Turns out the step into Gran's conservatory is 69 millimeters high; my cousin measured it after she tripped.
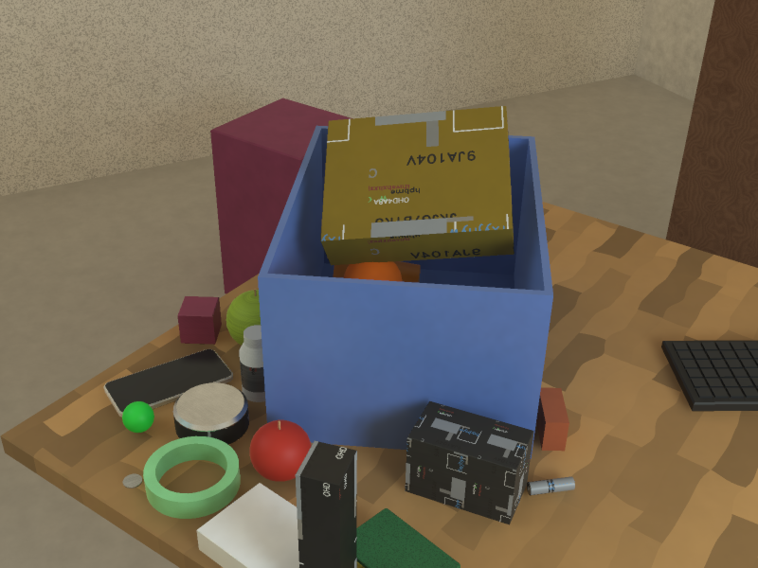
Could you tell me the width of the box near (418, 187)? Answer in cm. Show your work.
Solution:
Distance from the camera ≈ 109.5 cm
Edge pixels: (324, 191), (509, 180)
Size in the image = √((509 - 324)² + (191 - 180)²) = 185 px
Focal length ≈ 930 px
Physical size = distance from the camera · size in the image / focal length = 109.5 · 185 / 930 = 21.8 cm
